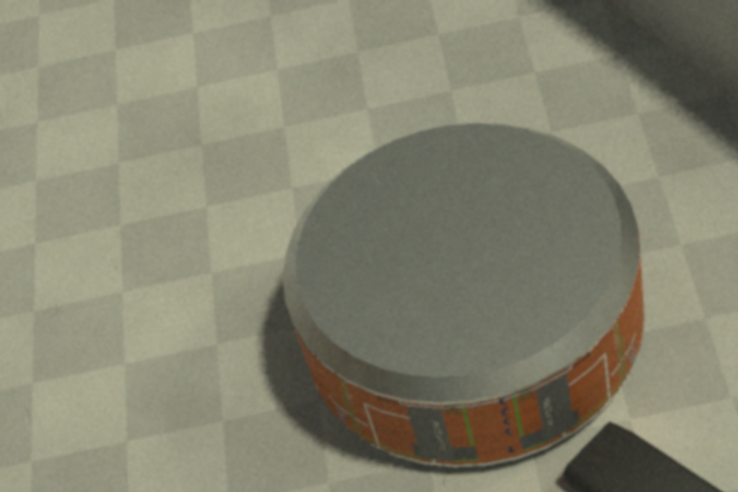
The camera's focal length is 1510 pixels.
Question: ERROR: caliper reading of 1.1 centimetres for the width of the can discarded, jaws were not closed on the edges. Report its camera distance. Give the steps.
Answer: Physical size ≈ 8.2 cm
Endpoints: (289, 313), (640, 277)
Size in the image = √((640 − 289)² + (313 − 277)²) = 353 px
Distance from the camera = focal length × physical size / size in the image = 1510 × 8.2 / 353 = 35.1 cm
